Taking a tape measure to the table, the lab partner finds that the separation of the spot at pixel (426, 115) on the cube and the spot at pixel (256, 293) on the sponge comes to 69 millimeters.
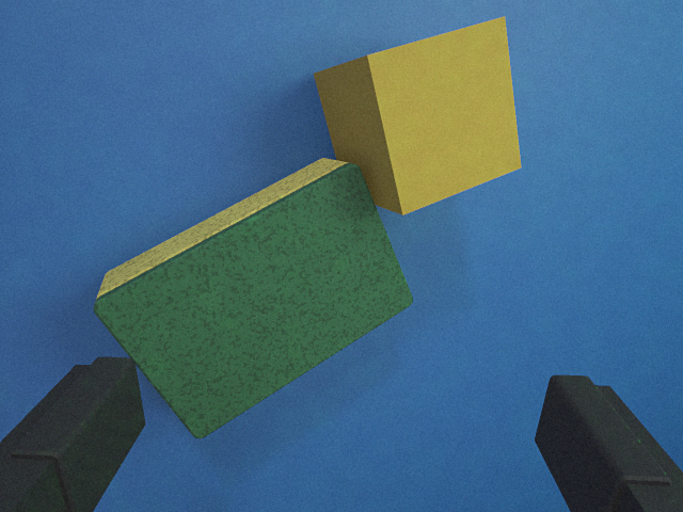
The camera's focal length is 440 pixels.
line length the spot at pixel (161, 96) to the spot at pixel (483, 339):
167 millimeters
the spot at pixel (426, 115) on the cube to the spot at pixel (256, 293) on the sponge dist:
69 millimeters
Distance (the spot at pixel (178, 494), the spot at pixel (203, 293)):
96 millimeters
